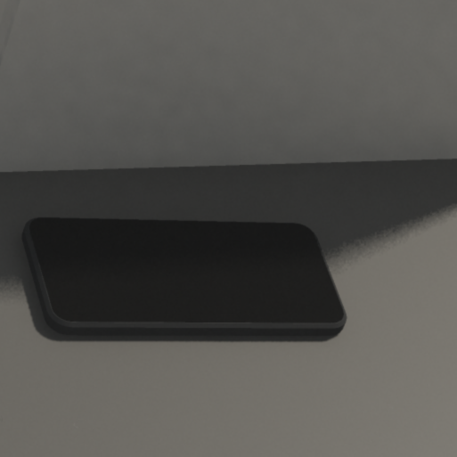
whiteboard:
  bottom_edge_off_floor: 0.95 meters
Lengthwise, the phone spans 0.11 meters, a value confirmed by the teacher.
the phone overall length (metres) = 0.11
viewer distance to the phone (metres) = 0.99
